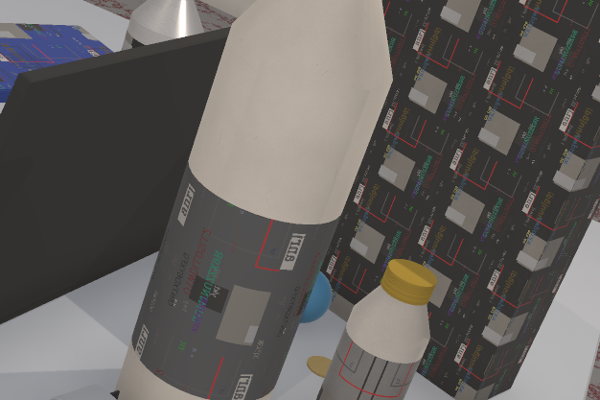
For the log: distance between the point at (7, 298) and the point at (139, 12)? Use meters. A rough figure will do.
The distance is about 0.38 m.
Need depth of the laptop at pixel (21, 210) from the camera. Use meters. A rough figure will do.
About 0.7 m from the camera.
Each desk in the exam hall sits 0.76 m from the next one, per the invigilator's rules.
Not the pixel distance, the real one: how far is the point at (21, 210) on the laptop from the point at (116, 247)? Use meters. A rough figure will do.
Straight line: 0.16 m.
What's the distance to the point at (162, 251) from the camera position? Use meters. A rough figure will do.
I'd say 0.71 m.
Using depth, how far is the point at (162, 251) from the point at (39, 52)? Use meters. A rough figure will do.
0.52 m or so.
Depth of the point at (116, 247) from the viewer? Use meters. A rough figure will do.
The depth is 0.86 m.
